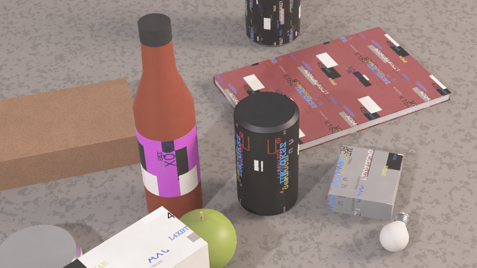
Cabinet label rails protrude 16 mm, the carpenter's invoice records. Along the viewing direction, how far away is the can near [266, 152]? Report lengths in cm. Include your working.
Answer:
True span ≈ 6.4 cm
Edge pixels: (235, 153), (298, 153)
Span in pixels = 298 − 235 = 63 px
Focal length ≈ 870 px
Distance = focal length × true span ÷ span in pixels = 870 × 6.4 ÷ 63 = 88.4 cm
